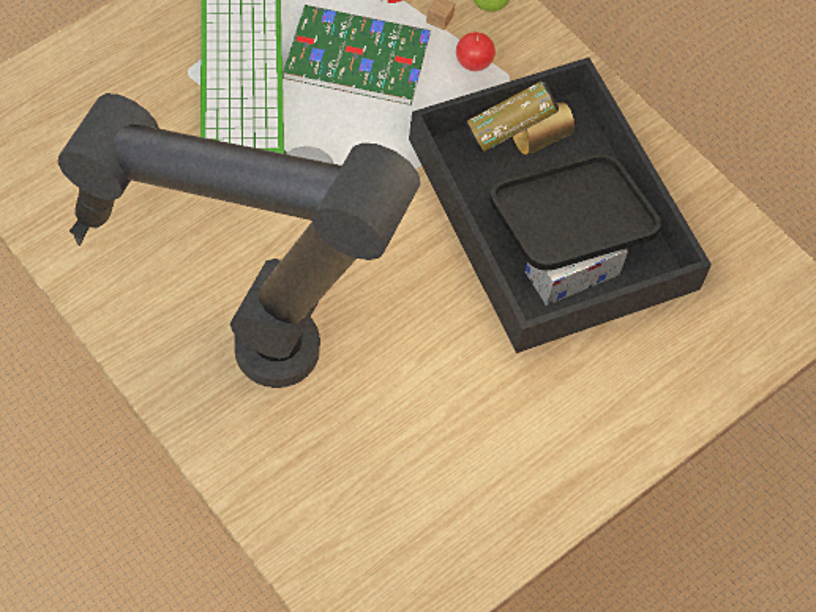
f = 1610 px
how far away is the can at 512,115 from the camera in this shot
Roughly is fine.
240 cm.

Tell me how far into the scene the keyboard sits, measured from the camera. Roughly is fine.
258 cm.

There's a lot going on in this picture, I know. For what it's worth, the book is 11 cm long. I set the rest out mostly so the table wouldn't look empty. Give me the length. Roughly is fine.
11 cm.

